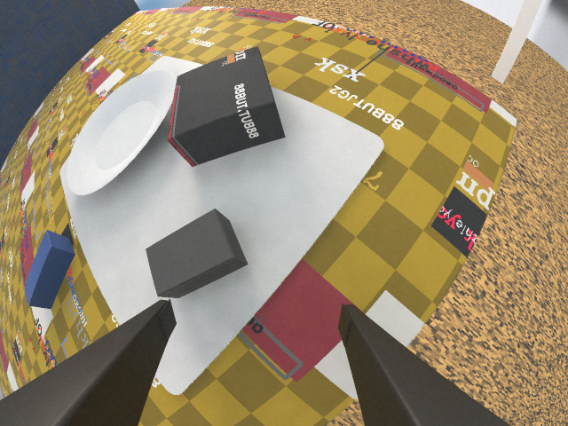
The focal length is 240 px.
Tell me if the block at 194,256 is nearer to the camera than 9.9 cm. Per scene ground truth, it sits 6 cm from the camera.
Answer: yes
